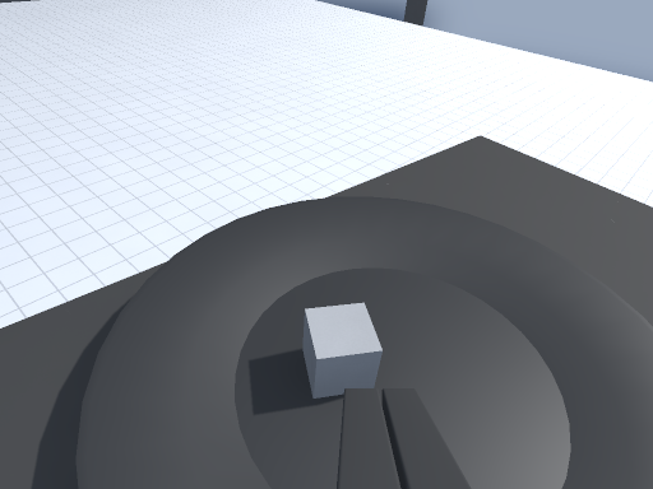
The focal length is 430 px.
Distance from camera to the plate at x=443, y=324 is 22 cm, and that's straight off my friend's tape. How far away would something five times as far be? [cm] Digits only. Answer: 110
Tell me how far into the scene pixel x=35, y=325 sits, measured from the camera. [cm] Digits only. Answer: 20.6
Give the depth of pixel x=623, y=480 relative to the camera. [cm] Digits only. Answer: 15.8
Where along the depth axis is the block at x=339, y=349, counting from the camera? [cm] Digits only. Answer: 17
